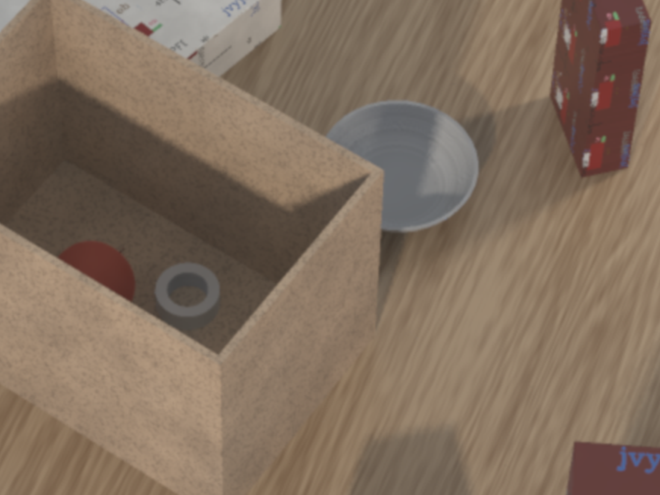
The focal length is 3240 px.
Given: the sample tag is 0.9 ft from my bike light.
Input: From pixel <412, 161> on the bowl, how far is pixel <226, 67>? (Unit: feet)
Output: 0.6 ft
